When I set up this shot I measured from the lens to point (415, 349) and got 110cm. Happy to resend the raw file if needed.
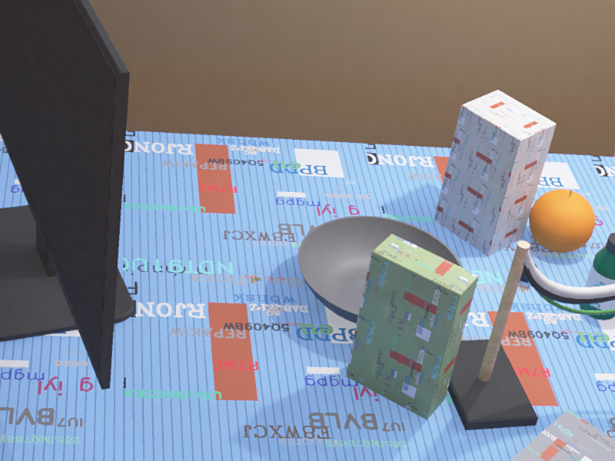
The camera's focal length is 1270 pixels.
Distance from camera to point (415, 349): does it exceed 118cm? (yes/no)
no
